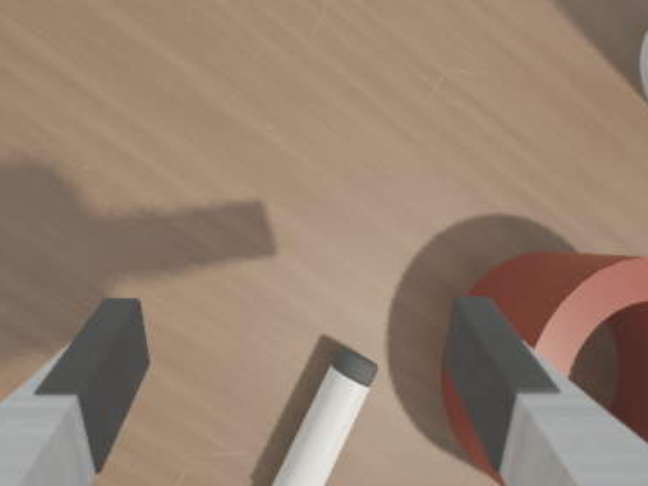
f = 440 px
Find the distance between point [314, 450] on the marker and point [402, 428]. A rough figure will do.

2 inches

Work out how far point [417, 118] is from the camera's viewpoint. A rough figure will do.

7 inches

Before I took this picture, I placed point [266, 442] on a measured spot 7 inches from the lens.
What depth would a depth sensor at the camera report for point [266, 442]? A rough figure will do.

7 inches

